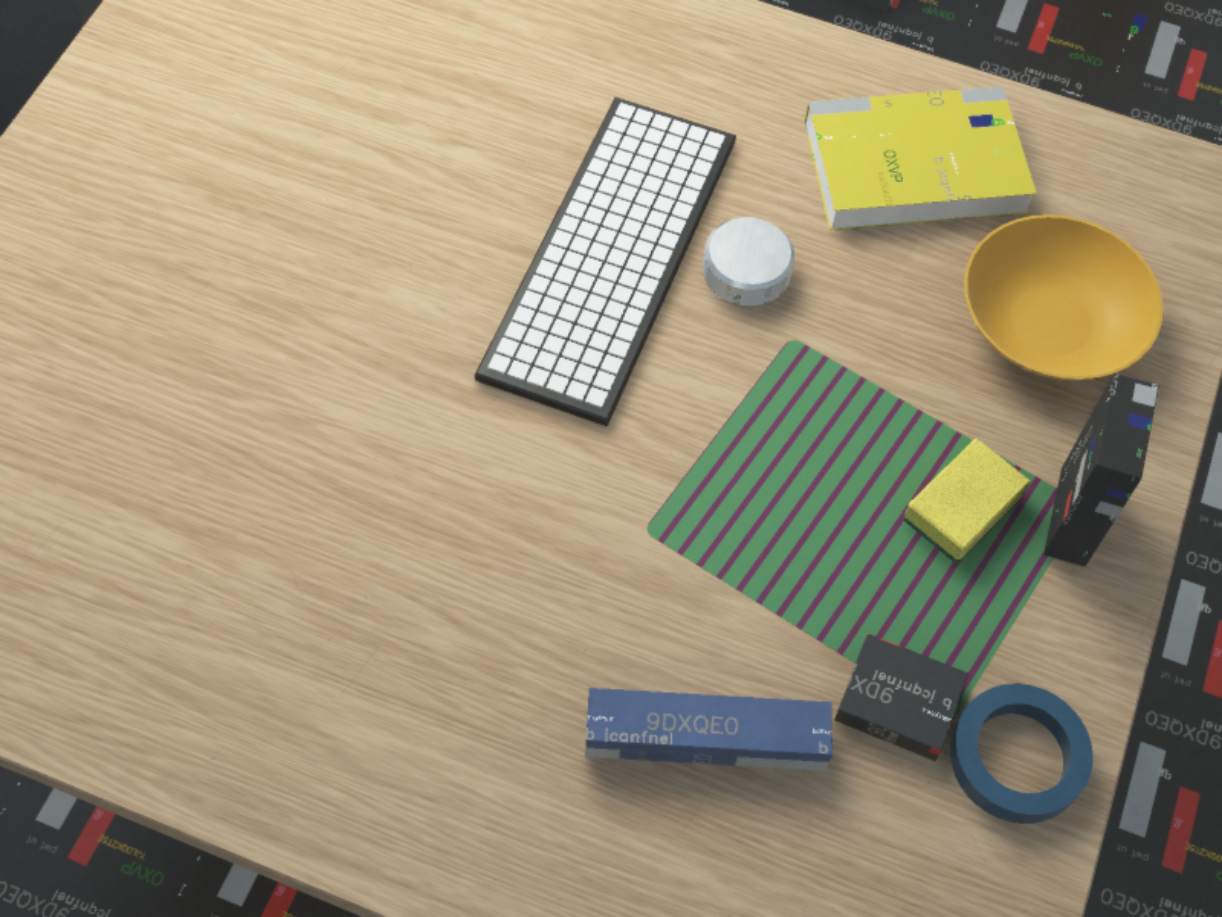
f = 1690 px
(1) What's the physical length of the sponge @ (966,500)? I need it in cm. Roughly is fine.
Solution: Approximately 10 cm
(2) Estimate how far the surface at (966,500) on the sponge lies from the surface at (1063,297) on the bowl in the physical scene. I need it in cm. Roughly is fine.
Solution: Approximately 27 cm
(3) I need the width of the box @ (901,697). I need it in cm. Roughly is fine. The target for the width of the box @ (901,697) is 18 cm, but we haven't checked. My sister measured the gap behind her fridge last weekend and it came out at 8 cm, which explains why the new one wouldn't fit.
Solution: Approximately 9 cm
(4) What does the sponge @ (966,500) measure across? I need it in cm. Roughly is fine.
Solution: Approximately 6 cm
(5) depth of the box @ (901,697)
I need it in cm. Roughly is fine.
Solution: Approximately 138 cm
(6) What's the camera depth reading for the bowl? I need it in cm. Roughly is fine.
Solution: Approximately 161 cm
